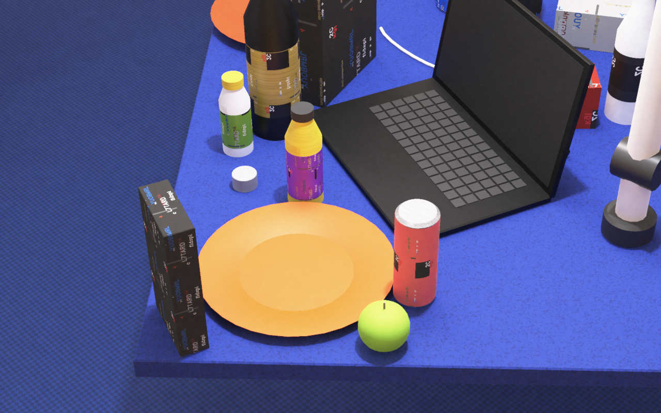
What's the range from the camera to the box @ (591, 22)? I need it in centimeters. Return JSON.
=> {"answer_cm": 183}
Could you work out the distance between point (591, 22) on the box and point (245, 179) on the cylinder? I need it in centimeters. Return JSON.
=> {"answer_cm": 64}
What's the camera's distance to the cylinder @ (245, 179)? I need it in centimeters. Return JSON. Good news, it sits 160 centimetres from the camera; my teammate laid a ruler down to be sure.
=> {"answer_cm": 160}
